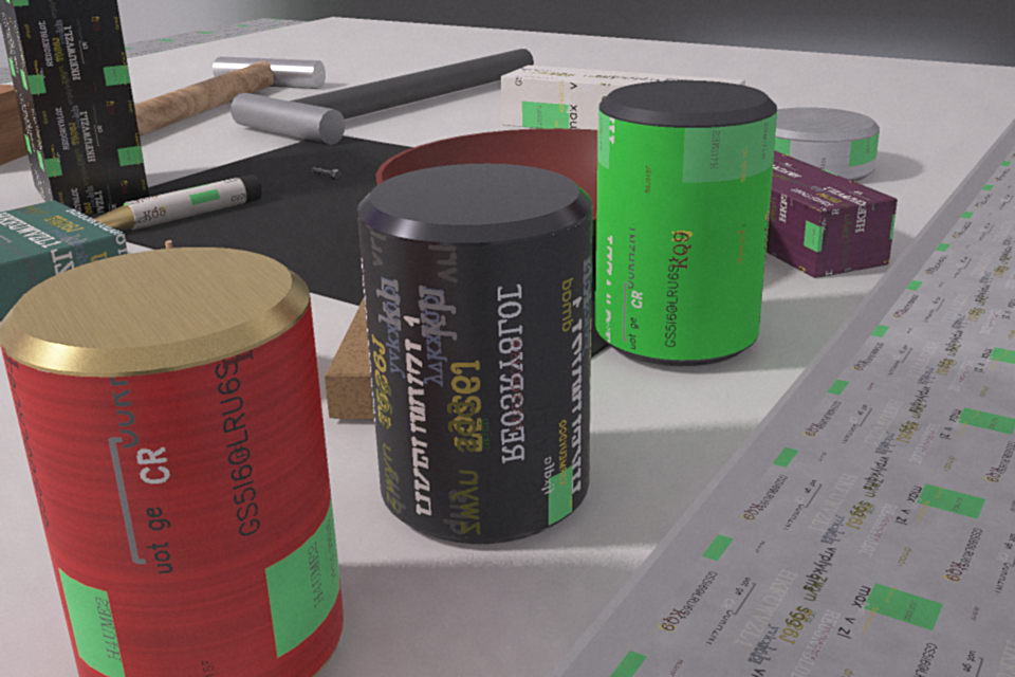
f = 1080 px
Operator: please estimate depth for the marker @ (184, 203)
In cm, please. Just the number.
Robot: 66.4
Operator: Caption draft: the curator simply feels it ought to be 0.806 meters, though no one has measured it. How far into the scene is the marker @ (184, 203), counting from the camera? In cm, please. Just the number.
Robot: 66.4
